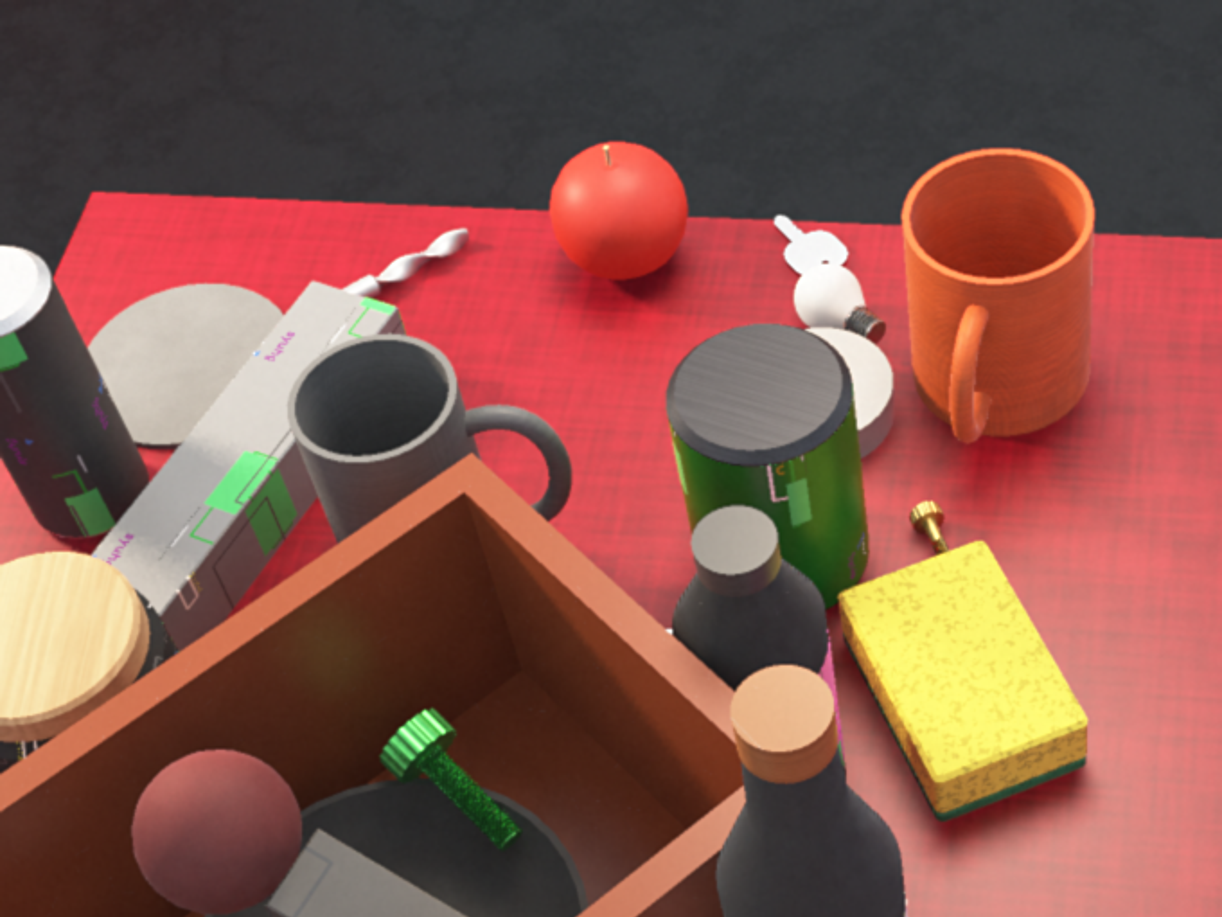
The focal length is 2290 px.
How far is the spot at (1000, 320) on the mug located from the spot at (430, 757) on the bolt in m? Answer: roughly 0.296 m
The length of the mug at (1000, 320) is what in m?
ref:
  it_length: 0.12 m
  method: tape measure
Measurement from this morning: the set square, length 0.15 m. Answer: 0.12 m
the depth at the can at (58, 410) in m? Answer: roughly 0.928 m
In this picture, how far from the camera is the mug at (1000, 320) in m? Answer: roughly 0.933 m
